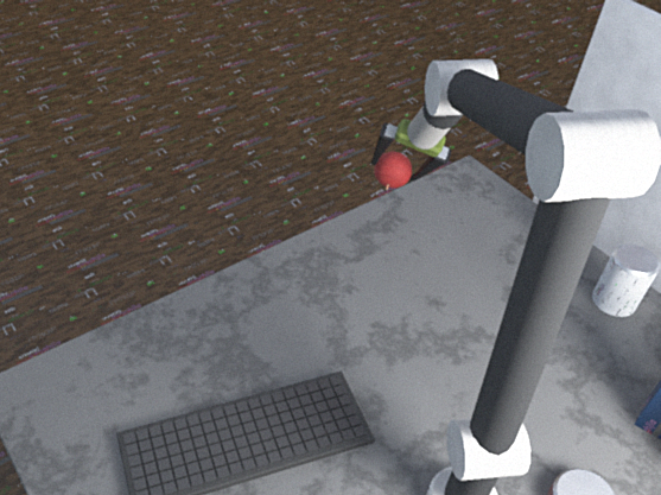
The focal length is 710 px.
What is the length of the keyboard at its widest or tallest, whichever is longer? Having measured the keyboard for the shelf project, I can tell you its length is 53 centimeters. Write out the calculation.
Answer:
Real span = 53.0 cm (as stated)
So the length is 53.0 cm.
